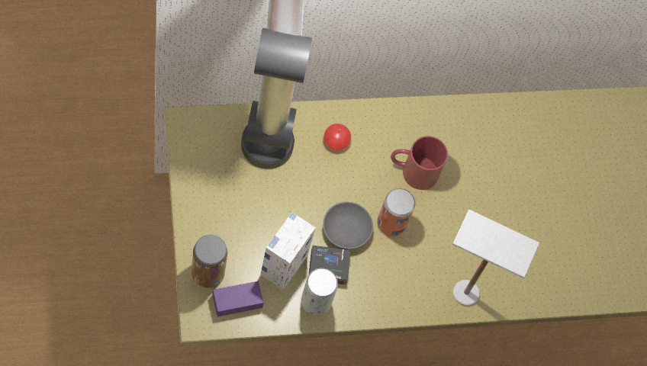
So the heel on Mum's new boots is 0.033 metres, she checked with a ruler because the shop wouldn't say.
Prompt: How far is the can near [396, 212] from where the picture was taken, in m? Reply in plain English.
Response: Its depth is about 3.09 metres.

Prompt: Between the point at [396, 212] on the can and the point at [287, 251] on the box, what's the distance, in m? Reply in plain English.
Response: It comes to 0.26 metres.

